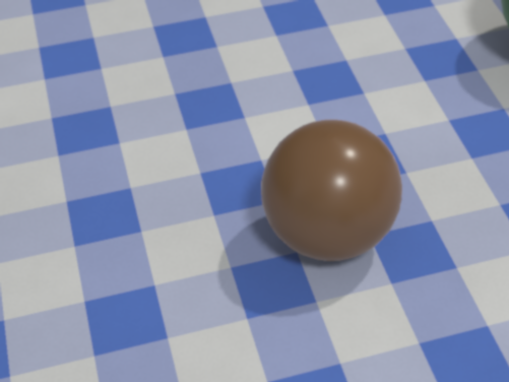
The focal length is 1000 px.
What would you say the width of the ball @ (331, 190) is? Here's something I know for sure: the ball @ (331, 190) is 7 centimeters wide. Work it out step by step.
Actual size ≈ 7.0 cm (as stated)
There's nothing to calculate: the width is 7.0 cm.
